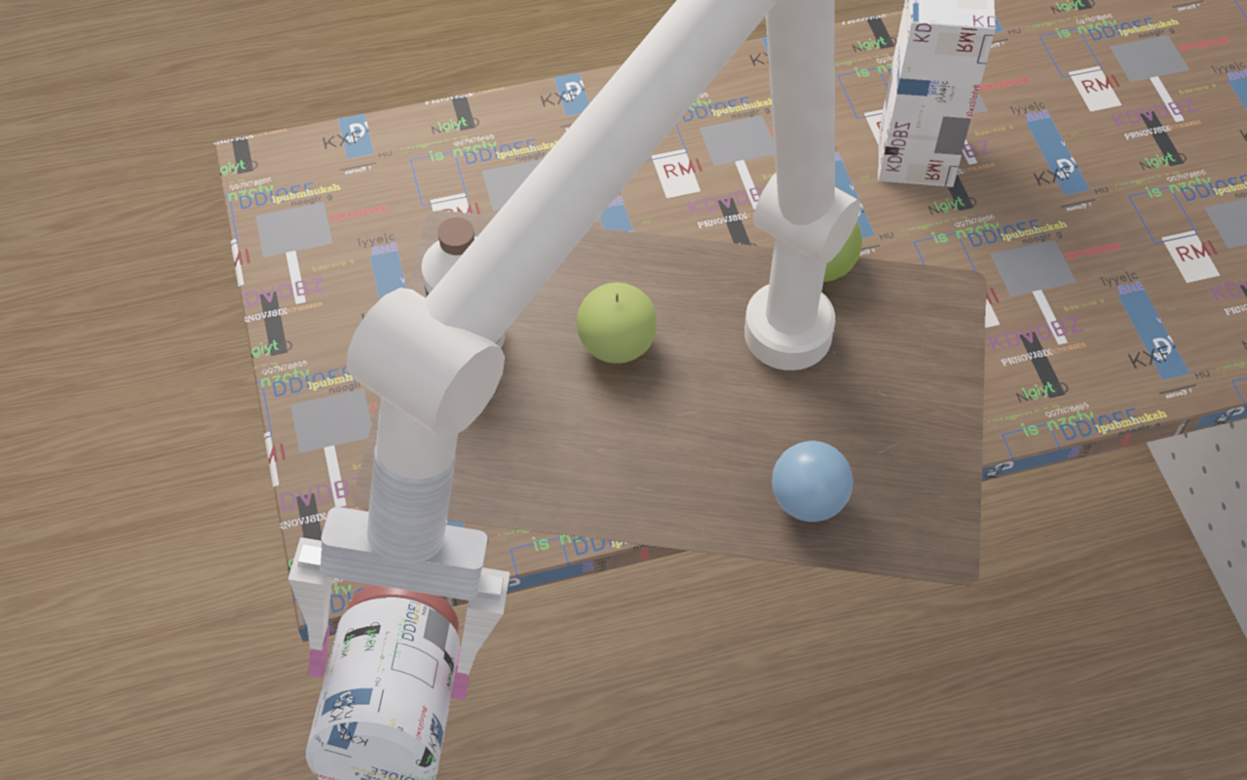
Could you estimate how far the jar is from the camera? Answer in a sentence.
The camera sees the jar at a depth of 106.8 centimeters.

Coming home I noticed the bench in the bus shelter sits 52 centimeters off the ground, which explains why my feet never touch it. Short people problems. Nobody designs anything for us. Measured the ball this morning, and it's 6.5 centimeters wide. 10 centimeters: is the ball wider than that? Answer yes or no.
No.

